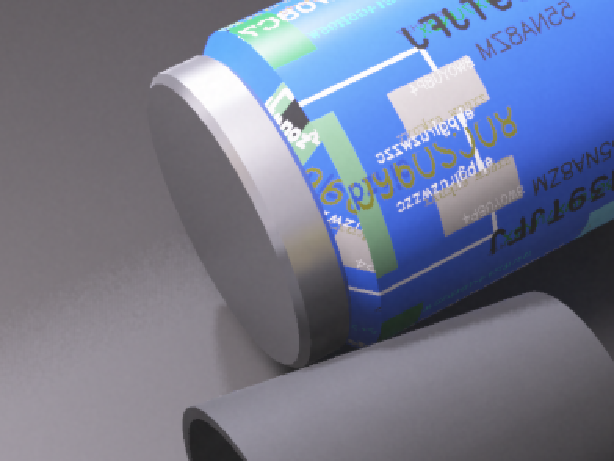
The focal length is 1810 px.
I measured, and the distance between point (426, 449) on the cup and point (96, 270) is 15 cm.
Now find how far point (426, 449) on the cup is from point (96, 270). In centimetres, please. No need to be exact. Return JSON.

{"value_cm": 15}

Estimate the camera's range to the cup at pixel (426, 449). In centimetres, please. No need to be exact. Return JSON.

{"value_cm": 40}

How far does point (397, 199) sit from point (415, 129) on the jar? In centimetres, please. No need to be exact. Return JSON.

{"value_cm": 2}

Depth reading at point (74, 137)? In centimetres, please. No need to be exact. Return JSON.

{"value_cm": 54}

